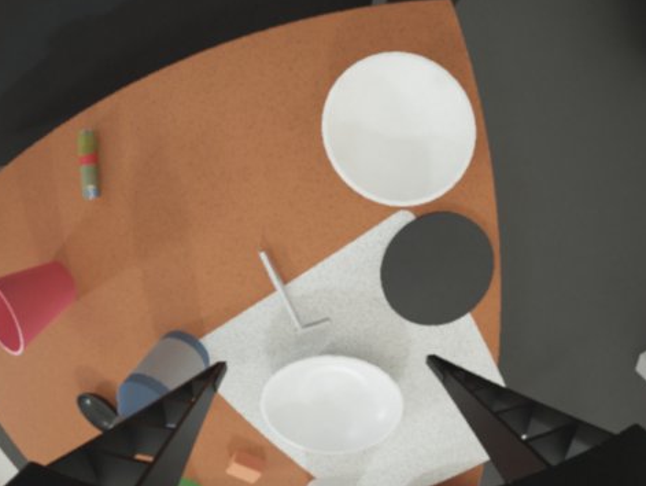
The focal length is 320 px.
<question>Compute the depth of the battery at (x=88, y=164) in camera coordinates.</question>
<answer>Close to 23.9 cm.</answer>
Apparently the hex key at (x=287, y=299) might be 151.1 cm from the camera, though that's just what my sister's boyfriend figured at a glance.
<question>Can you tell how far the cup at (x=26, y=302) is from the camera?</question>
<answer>The cup at (x=26, y=302) sits about 21.4 cm away.</answer>
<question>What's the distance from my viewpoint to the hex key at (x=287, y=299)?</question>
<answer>Its depth is about 27.3 cm.</answer>
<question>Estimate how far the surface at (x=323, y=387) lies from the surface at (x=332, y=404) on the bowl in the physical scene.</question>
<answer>approx 2.5 cm</answer>
